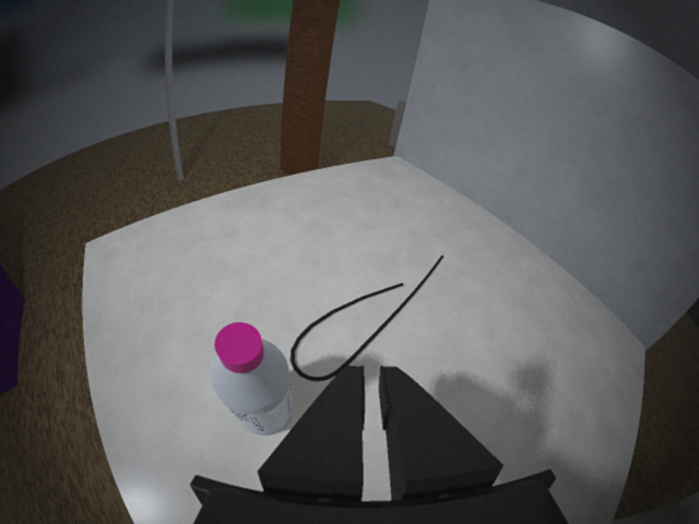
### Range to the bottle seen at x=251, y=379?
0.16 meters

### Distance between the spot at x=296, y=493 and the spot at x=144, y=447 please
0.26 meters

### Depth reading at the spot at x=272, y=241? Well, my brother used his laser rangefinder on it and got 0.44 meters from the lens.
0.44 meters

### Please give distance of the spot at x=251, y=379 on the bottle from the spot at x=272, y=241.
0.31 meters

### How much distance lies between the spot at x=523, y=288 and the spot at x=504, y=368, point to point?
0.2 meters

